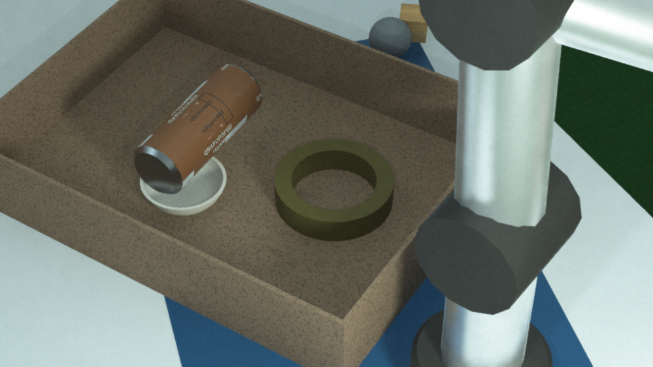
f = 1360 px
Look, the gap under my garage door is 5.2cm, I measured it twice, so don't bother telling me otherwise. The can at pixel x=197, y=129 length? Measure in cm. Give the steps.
Distance from the camera ≈ 122.1 cm
Edge pixels: (145, 182), (252, 75)
Size in pixels = sqrt((252 - 145)^2 + (182 - 75)^2) = 151 px
Physical size = distance from the camera * size in pixels / focal length = 122.1 * 151 / 1360 = 13.6 cm
